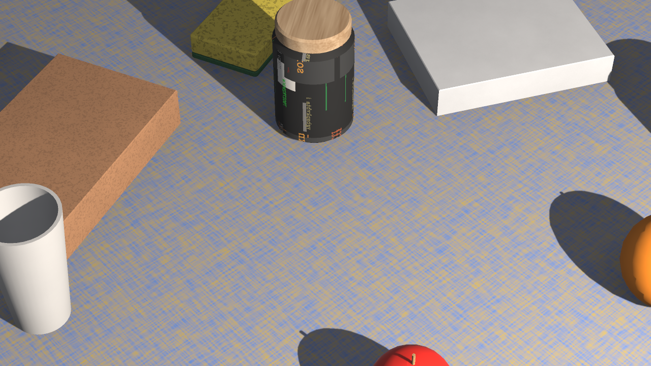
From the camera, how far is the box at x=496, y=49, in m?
The camera is 1.201 m from the box at x=496, y=49.
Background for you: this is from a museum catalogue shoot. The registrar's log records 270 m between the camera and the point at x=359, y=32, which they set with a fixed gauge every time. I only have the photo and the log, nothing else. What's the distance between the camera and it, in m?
Roughly 1.273 m. The 270 m figure must have the wrong number or unit.
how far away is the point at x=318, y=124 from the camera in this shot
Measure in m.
It's roughly 1.13 m from the lens.
